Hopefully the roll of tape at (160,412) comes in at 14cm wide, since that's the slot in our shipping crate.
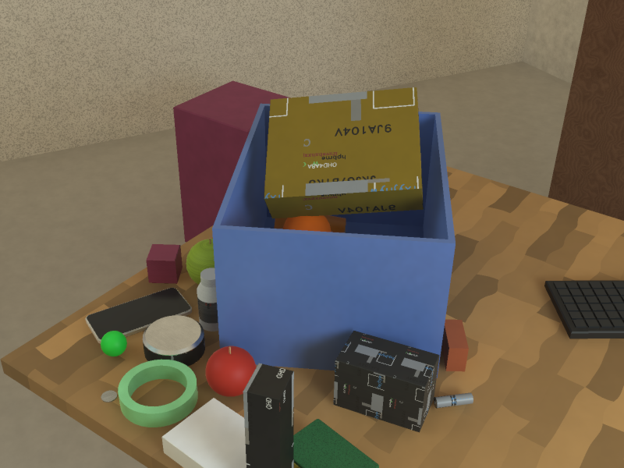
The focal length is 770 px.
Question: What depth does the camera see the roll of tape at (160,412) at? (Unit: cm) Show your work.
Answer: Physical span ≈ 9.9 cm
Opposite edges: (119, 399), (197, 386)
Apparent span = sqrt((197 - 119)^2 + (399 - 386)^2) = 79 px
Distance from the camera = focal length * physical span / apparent span = 770 * 9.9 / 79 = 96.5 cm
